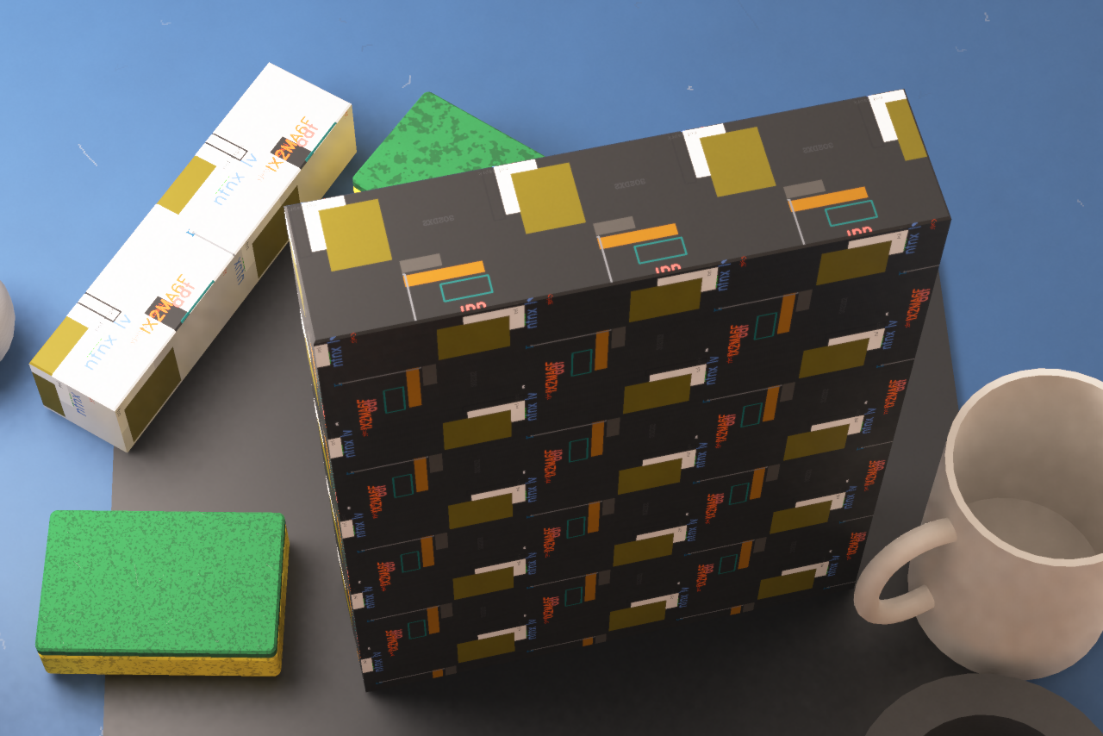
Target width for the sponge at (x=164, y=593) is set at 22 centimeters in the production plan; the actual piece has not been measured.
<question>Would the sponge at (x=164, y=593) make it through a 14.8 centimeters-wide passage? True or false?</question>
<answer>True</answer>
